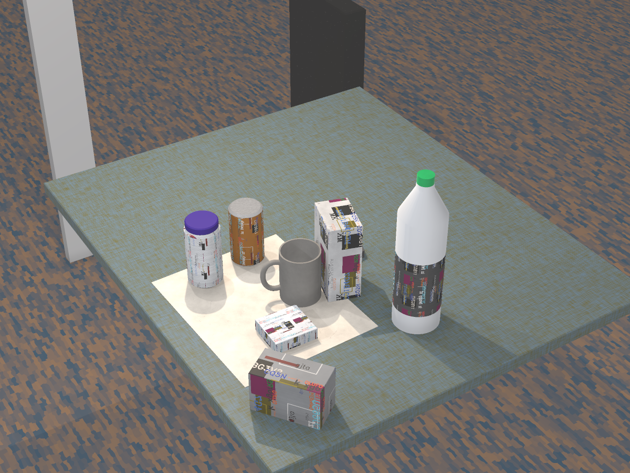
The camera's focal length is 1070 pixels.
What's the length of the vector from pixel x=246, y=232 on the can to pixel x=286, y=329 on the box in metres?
0.23 metres
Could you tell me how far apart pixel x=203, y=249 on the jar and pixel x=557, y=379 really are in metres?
1.54 metres
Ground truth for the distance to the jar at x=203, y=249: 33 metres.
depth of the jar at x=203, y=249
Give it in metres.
About 1.96 metres, going by the photo. Is 33 metres a typo?
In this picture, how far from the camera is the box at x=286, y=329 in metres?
1.89 metres
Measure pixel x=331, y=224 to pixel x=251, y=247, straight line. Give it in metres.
0.21 metres
